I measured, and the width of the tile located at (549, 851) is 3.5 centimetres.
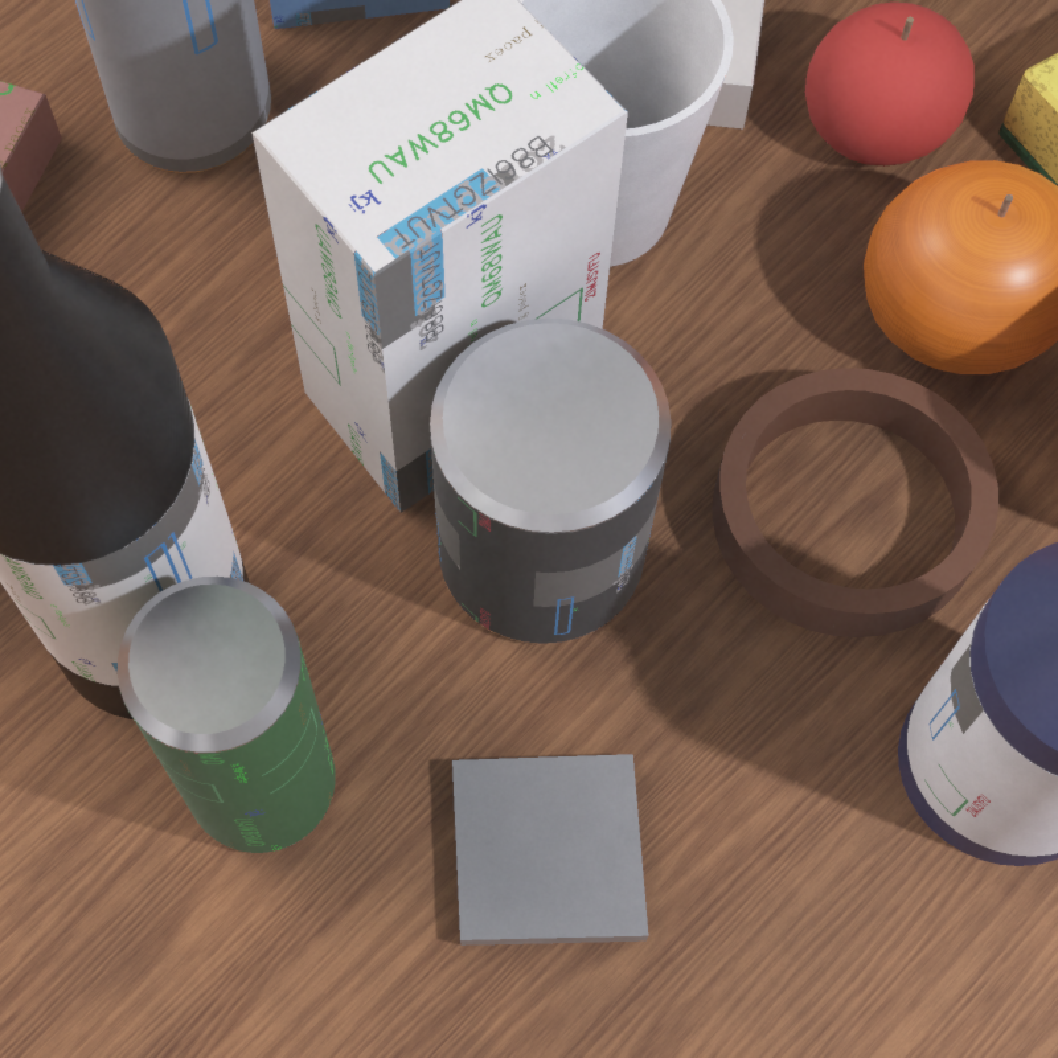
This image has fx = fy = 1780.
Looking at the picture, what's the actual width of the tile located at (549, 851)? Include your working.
Actual size ≈ 3.5 cm (your figure)
There's nothing to calculate: the width is 3.5 cm.
